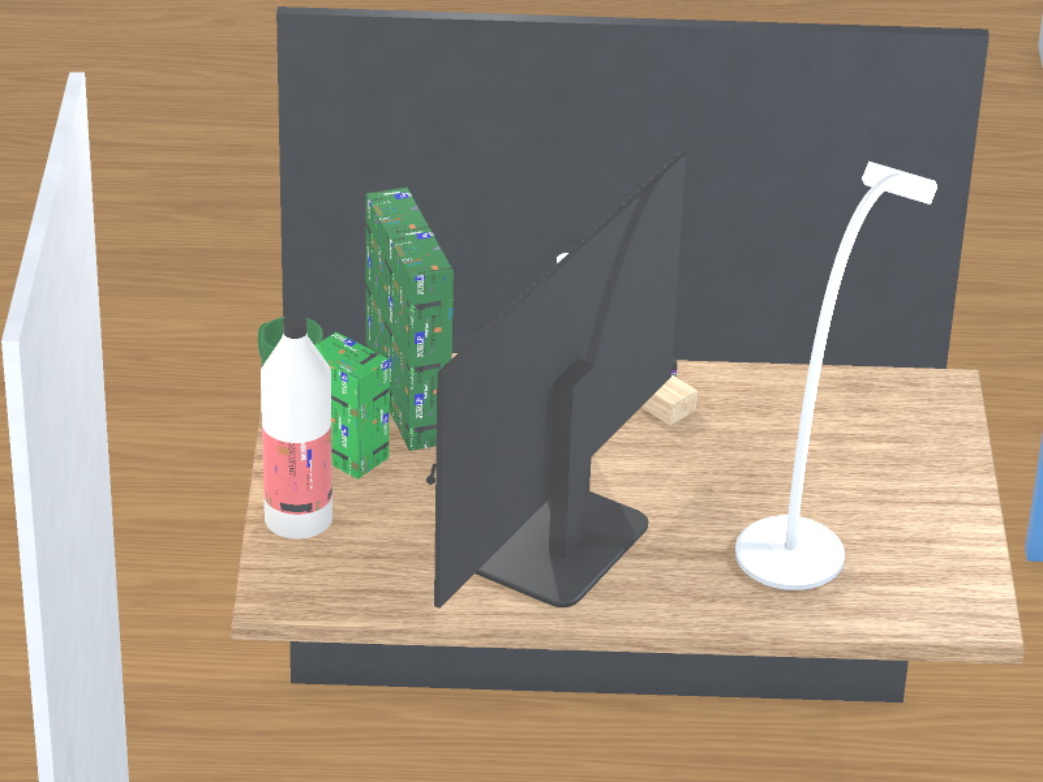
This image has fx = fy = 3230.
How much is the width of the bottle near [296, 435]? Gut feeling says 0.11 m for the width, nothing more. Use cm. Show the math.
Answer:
Distance from the camera ≈ 406.6 cm
Endpoints: (263, 426), (330, 425)
Size in the image = sqrt((330 - 263)^2 + (426 - 425)^2) = 67 px
True size = distance from the camera * size in the image / focal length = 406.6 * 67 / 3230 = 8.4 cm
